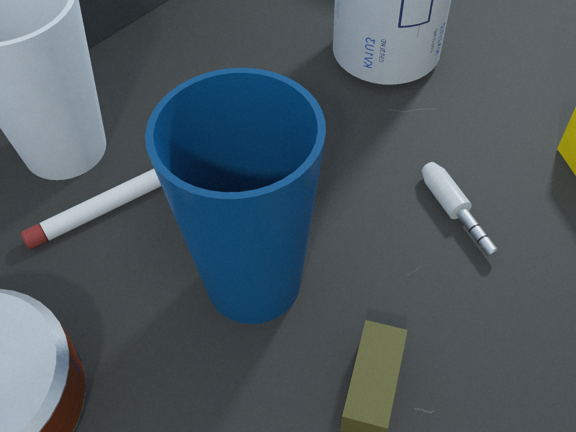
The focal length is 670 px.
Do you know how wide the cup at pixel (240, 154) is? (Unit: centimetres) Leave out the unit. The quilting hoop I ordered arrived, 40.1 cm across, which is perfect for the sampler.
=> 6.2
